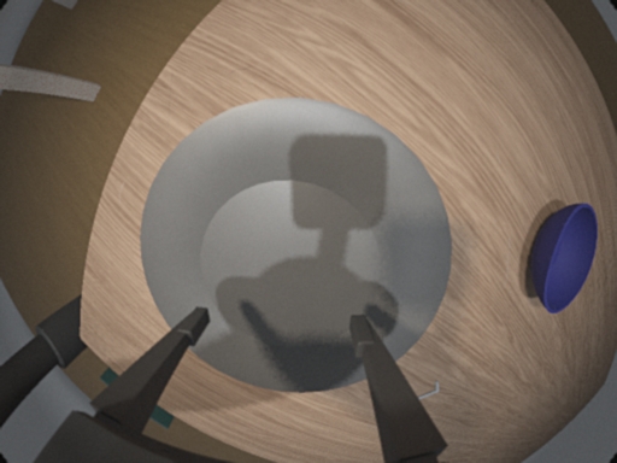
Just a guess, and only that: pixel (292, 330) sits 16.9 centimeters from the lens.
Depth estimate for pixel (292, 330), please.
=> ~14.8 centimeters
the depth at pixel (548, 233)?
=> ~10.2 centimeters
